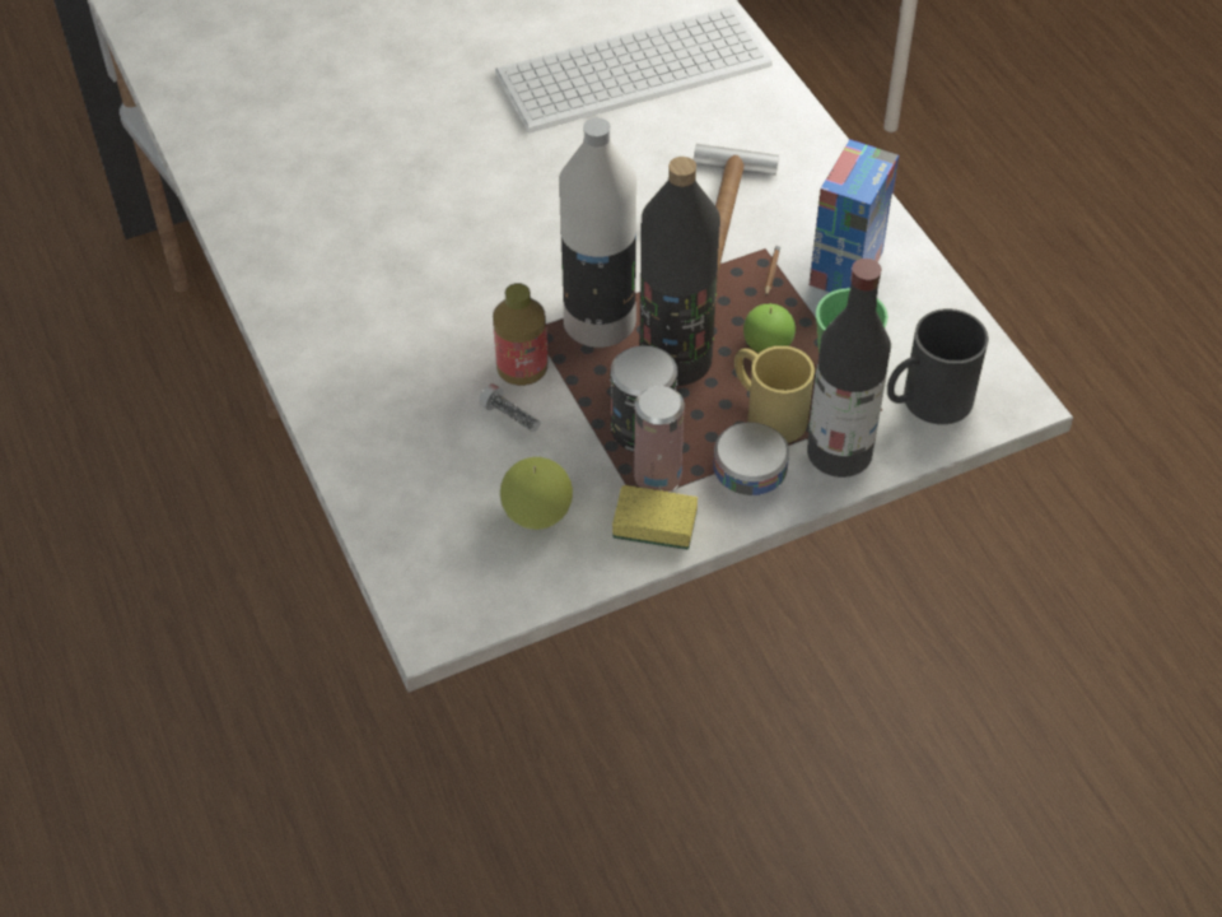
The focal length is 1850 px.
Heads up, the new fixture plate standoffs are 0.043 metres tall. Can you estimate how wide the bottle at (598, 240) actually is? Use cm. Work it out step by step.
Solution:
Depth ≈ 209.9 cm
Edge pixels: (560, 232), (635, 232)
Apparent size = 635 − 560 = 75 px
True size = depth × apparent size ÷ focal length = 209.9 × 75 ÷ 1850 = 8.5 cm
